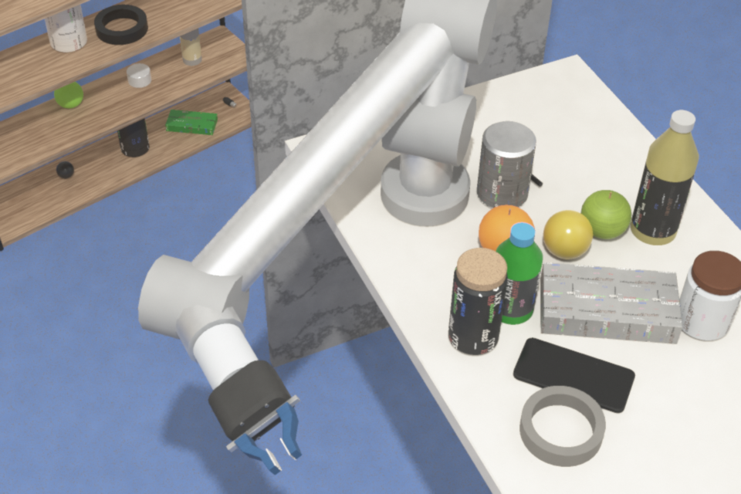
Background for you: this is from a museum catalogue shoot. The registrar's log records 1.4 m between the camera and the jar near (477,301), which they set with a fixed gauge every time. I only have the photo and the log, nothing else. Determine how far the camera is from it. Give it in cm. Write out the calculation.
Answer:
Distance = 140.0 cm (from the question)
No estimate is needed, so the answer is 140.0 cm.
